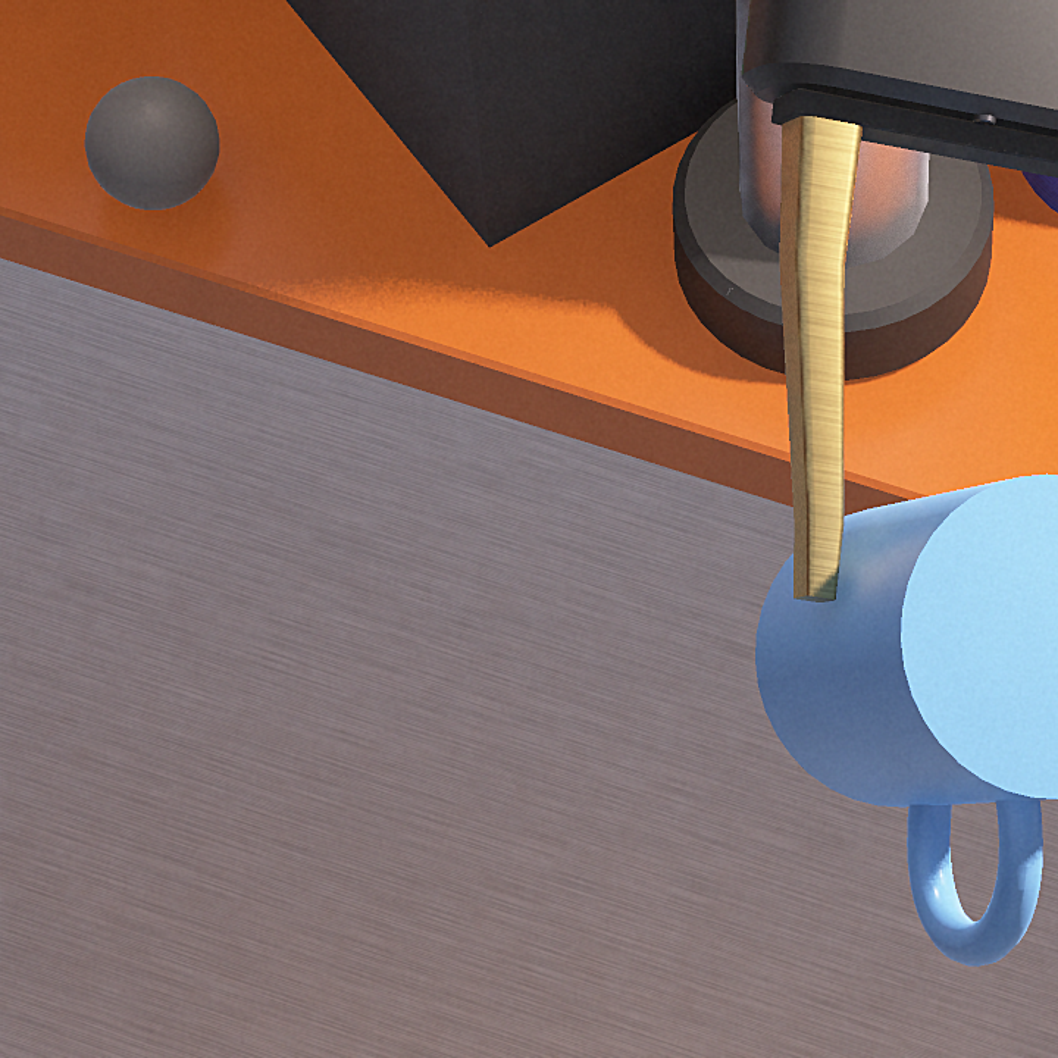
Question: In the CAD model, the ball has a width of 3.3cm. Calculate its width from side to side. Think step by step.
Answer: Physical span ≈ 3.3 cm (from the question)
Answer: 3.3 cm
